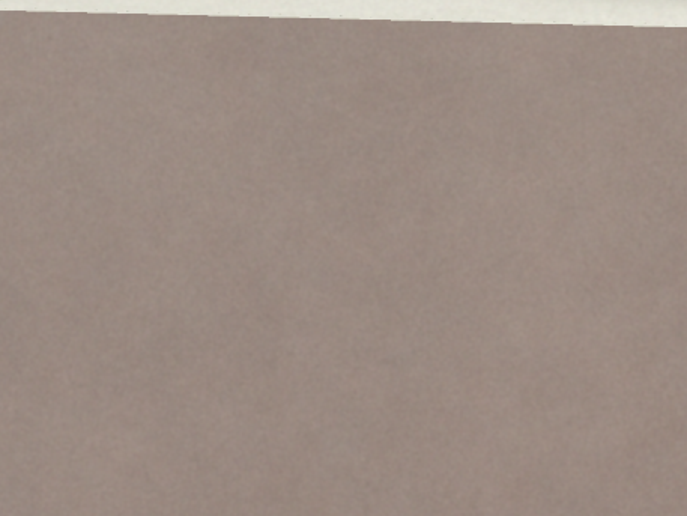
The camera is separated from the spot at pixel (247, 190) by 26.7 inches.
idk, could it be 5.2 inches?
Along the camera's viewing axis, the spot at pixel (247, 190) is 26.7 inches out.
